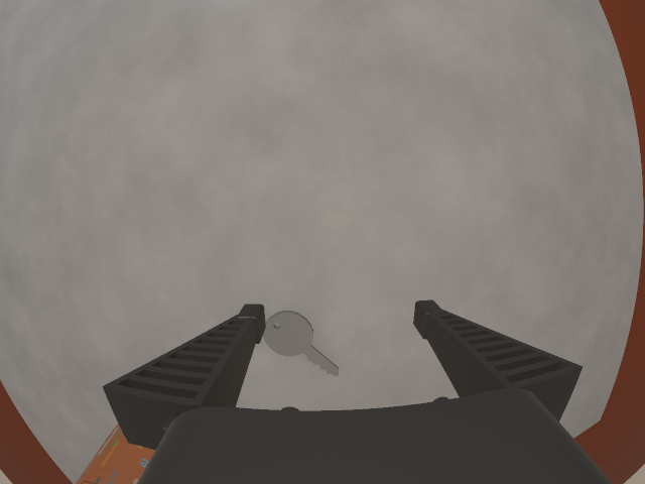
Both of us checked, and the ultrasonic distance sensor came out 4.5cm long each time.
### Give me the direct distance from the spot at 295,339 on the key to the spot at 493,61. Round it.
~20cm

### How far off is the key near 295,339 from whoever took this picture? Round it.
~16cm

